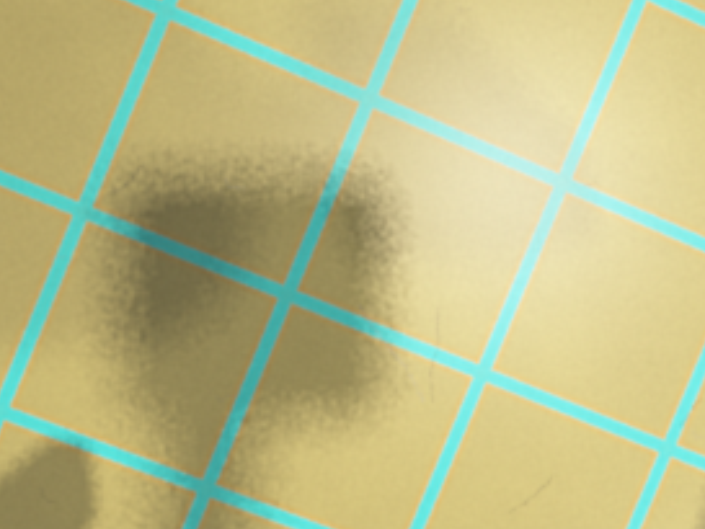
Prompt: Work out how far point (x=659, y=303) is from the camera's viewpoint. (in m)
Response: 0.166

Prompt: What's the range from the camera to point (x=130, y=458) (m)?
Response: 0.174

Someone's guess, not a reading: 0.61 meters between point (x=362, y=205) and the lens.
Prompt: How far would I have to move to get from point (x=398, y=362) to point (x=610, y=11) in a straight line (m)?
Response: 0.073

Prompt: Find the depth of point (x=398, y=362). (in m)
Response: 0.17

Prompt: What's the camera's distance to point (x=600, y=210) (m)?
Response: 0.166

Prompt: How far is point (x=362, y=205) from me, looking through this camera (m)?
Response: 0.169

